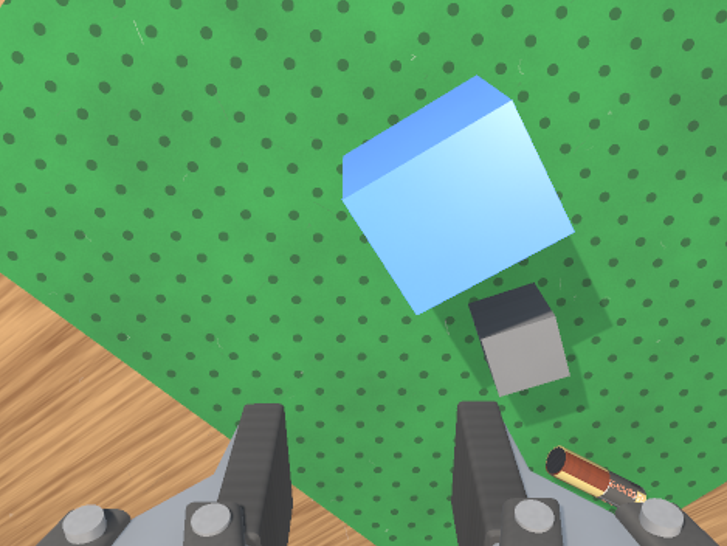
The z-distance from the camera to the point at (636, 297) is 25 centimeters.
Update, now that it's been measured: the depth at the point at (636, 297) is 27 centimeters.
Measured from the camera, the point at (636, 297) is 27 centimeters away.
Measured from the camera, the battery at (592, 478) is 30 centimeters away.
